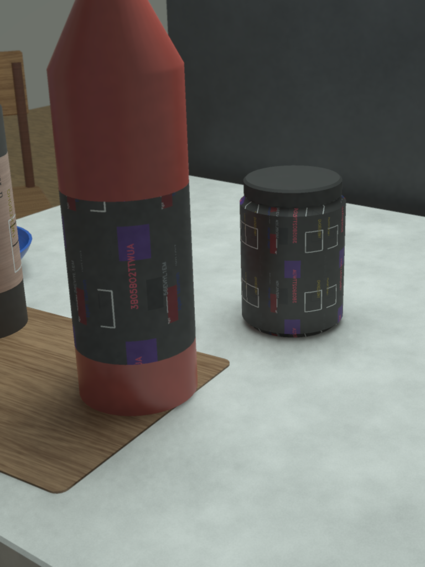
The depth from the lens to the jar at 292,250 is 67.2 cm.
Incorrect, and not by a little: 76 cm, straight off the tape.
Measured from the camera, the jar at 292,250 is 76 cm away.
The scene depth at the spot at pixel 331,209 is 76 cm.
